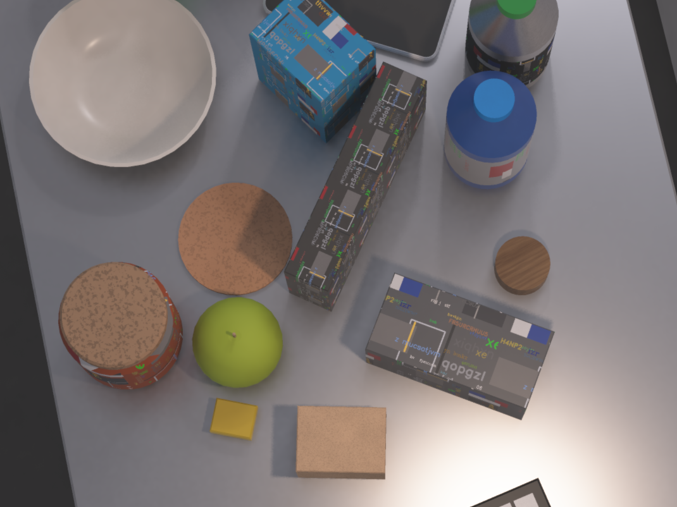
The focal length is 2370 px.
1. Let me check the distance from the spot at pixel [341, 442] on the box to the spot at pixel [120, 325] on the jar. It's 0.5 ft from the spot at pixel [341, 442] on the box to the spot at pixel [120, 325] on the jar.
0.5 ft.
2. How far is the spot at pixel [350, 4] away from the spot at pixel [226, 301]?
0.7 ft.
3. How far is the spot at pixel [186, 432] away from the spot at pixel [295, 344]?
0.3 ft.
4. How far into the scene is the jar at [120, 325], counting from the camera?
4.6 ft.
